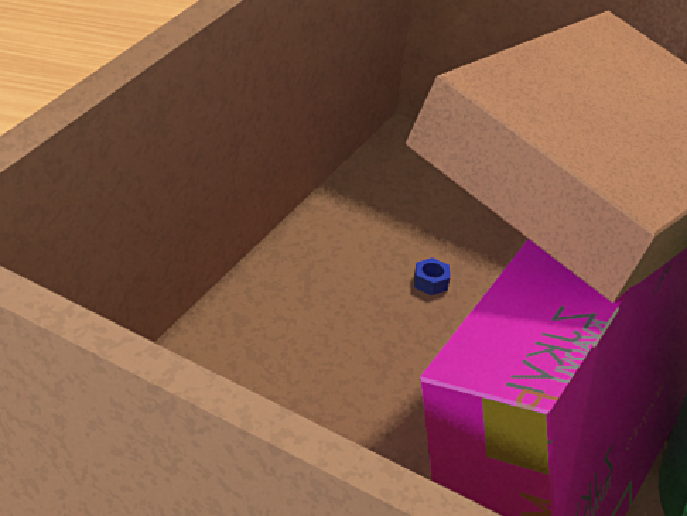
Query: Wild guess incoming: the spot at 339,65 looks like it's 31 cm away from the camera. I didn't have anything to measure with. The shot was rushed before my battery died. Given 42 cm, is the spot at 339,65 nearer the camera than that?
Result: No
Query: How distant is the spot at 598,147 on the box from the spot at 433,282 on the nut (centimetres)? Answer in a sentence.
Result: It comes to 13 cm.
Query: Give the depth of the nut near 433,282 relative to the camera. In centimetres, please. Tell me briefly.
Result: Maybe 51 cm.
